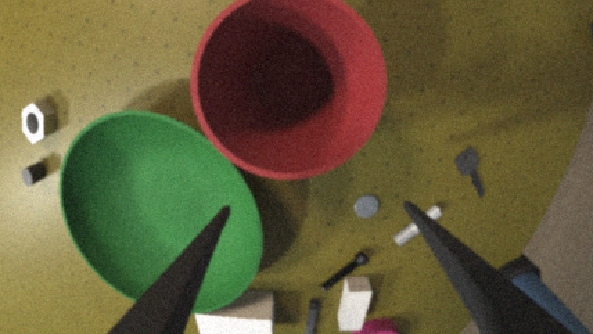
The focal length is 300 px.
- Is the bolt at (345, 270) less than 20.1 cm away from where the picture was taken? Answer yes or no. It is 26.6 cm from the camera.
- no
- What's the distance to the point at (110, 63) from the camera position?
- 21.2 cm
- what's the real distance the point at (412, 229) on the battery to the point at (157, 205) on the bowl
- 23.4 cm
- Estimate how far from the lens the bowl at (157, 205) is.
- 24.9 cm
